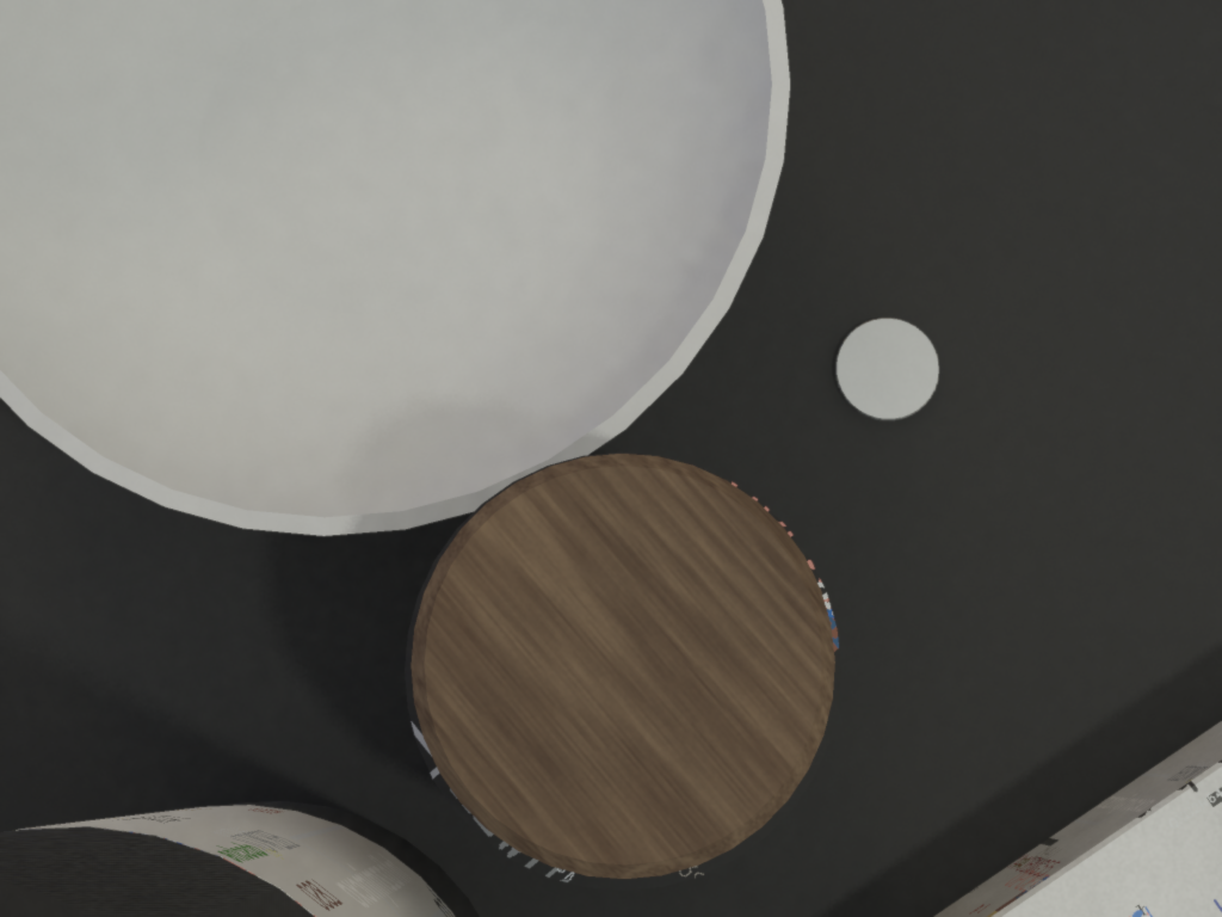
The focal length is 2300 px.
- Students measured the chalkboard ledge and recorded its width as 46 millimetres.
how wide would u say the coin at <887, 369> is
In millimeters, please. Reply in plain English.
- About 19 millimetres across.
